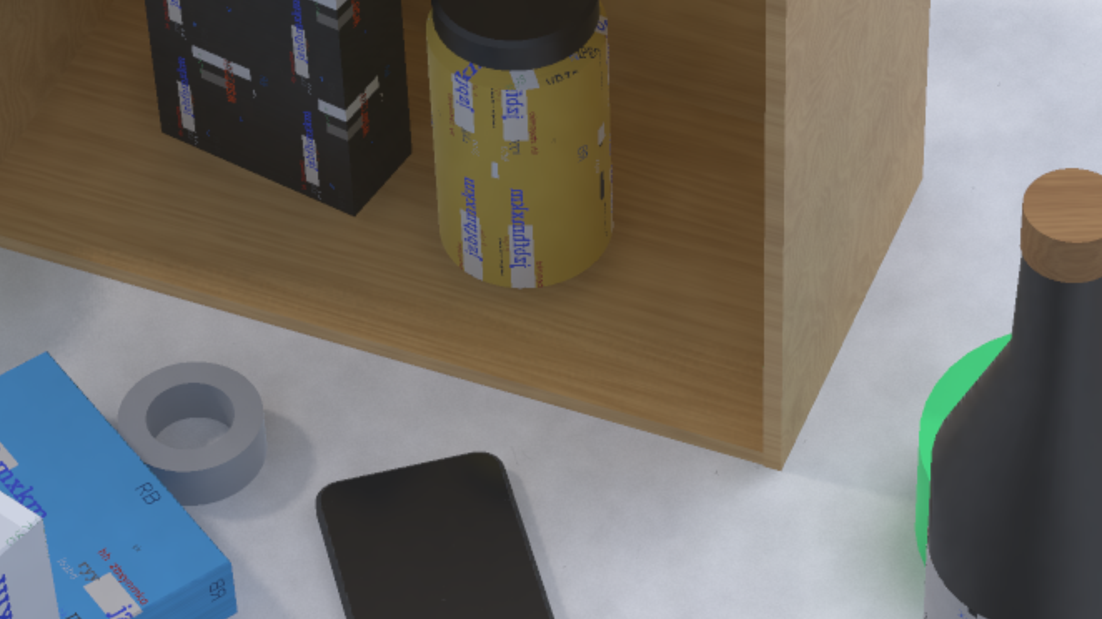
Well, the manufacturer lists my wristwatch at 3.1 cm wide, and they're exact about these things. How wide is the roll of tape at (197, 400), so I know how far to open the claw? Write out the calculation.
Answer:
Depth ≈ 161.0 cm
Edge pixels: (152, 469), (251, 382)
Apparent size = √((251 − 152)² + (469 − 382)²) = 132 px
Focal length ≈ 4480 px
Real size = depth × apparent size / focal length = 161.0 × 132 / 4480 = 4.7 cm
